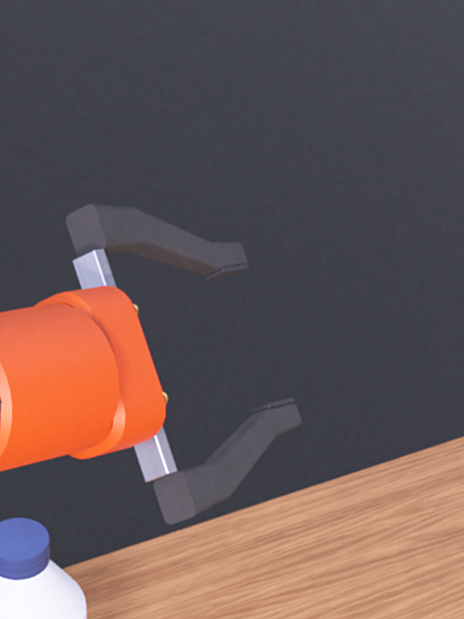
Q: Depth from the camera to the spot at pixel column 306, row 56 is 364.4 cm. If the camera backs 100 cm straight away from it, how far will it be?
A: That comes to 464.4 cm.
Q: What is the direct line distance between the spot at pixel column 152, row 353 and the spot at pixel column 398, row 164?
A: The direct distance between the spot at pixel column 152, row 353 and the spot at pixel column 398, row 164 works out to 61.7 cm.
